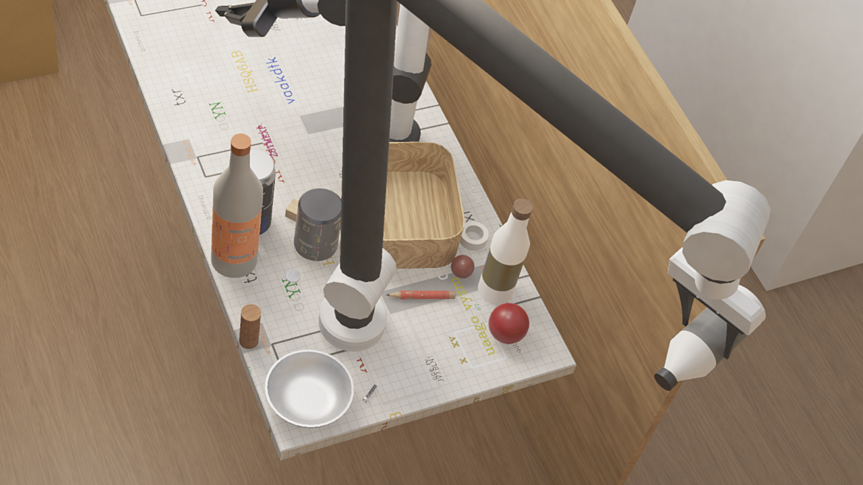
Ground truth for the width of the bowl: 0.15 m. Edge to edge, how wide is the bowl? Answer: 0.15 m
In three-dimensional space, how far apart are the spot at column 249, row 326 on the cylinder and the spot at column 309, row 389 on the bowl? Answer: 0.15 m
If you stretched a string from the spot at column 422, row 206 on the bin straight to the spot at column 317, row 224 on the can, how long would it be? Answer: 0.28 m
